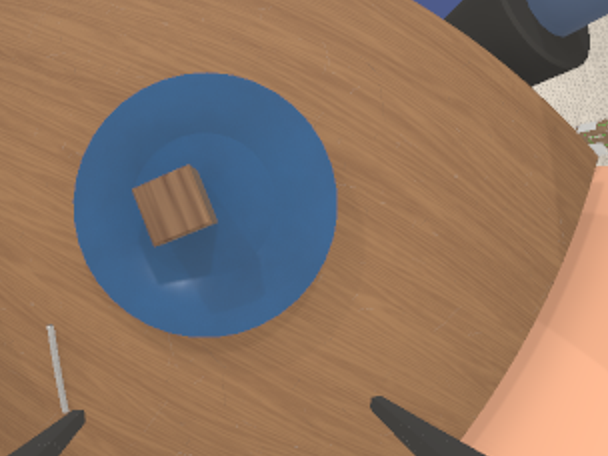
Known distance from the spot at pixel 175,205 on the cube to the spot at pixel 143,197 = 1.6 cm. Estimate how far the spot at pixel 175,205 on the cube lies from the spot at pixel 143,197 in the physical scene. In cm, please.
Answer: 1.6 centimeters
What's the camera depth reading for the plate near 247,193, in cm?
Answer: 20.2 centimeters
